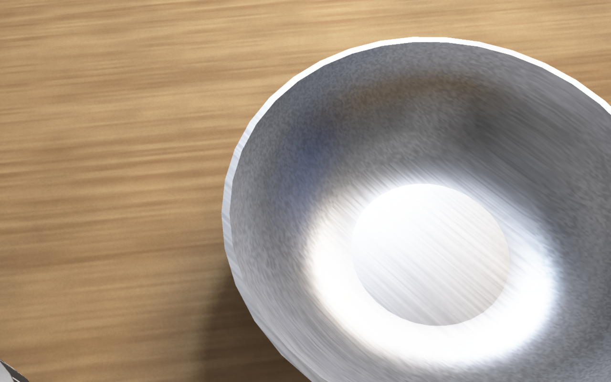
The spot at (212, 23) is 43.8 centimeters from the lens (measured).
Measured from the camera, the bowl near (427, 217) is 34.8 centimeters away.
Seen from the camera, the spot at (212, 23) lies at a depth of 43.8 centimeters.
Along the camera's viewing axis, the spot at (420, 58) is 35.3 centimeters out.
